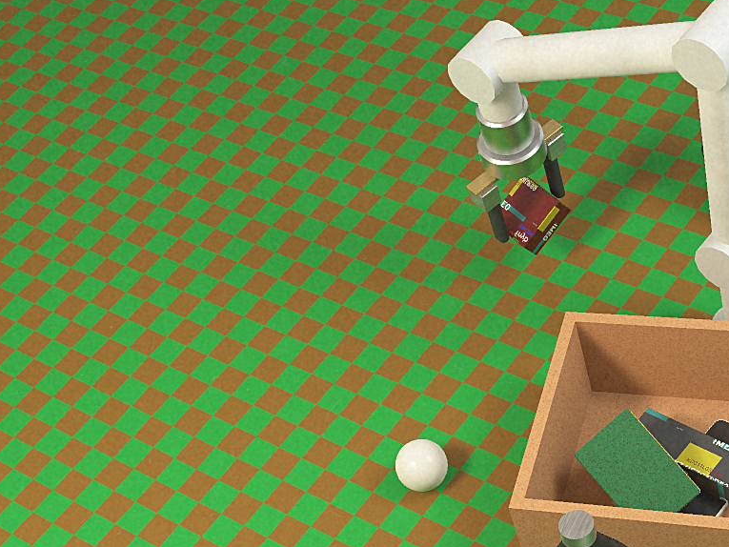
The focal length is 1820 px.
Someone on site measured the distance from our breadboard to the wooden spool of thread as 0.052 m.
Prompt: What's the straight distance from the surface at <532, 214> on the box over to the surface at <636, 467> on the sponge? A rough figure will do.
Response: 0.4 m

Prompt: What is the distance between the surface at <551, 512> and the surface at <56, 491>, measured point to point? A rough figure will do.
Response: 0.6 m

